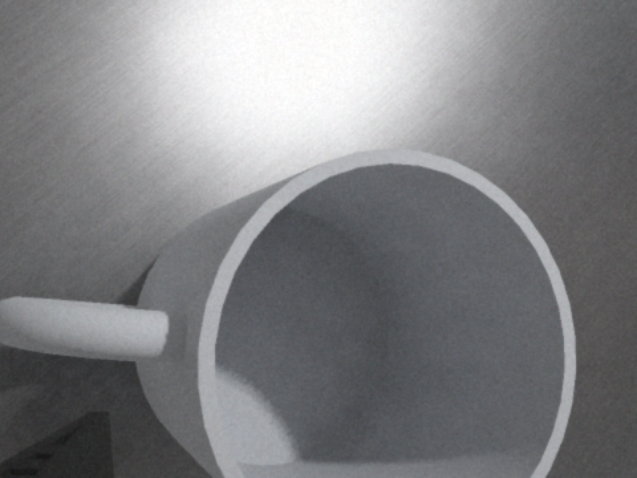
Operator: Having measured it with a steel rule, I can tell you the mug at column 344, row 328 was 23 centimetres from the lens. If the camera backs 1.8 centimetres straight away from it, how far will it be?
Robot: 24.8 centimetres
